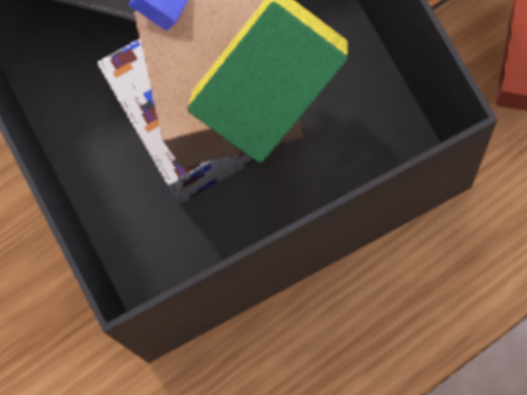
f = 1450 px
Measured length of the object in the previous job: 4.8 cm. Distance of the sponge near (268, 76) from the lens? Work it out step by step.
Physical span: about 10.4 cm
Edge pixels: (222, 135), (315, 17)
Span in pixels = sqrt((315 - 222)^2 + (135 - 17)^2) = 150 px
Distance from the camera = focal length * physical span / span in pixels = 1450 * 10.4 / 150 = 100.5 cm
